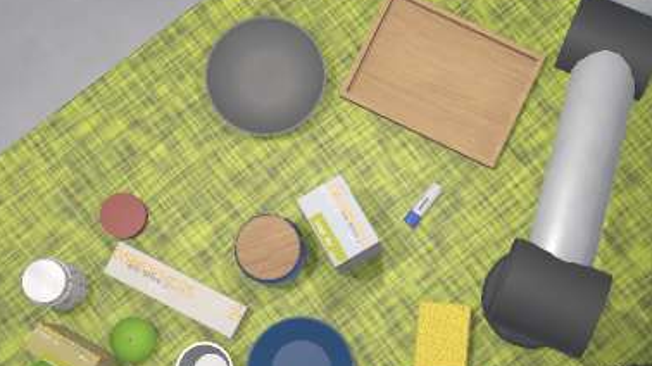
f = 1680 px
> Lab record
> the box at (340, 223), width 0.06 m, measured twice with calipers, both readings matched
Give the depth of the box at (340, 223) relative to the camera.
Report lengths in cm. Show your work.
Actual span ≈ 6.0 cm (from the question)
Edge pixels: (317, 237), (361, 212)
Span in pixels = √((361 - 317)² + (237 - 212)²) = 51 px
Distance from the camera = focal length · actual span / span in pixels = 1680 · 6.0 / 51 = 197.6 cm
